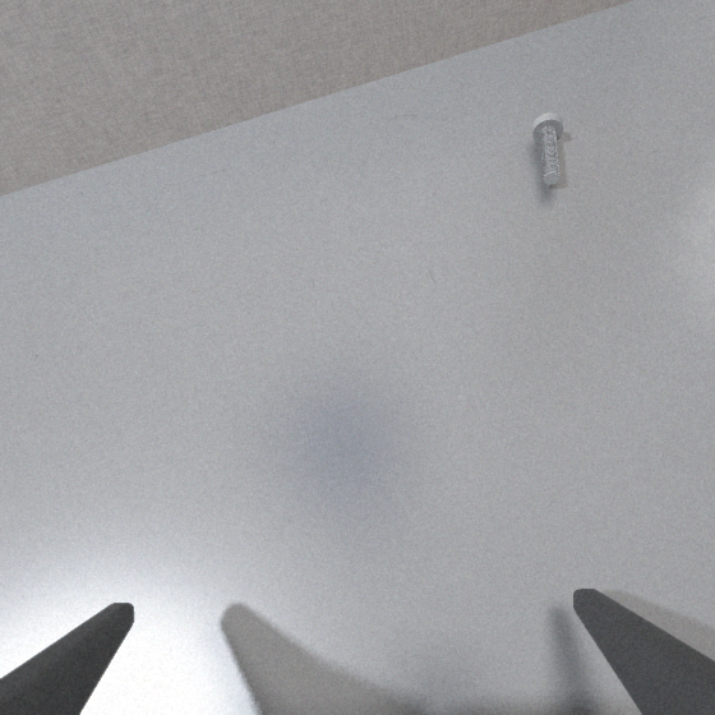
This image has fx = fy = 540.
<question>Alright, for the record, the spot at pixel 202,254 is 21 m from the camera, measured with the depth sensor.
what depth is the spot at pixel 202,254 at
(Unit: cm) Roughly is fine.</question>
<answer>I think there's been a mix-up: it looks like 21 cm, not 21 m.</answer>
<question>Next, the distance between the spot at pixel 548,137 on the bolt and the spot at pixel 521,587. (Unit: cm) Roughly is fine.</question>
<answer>16 cm.</answer>
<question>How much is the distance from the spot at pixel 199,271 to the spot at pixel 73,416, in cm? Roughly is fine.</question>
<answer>7 cm.</answer>
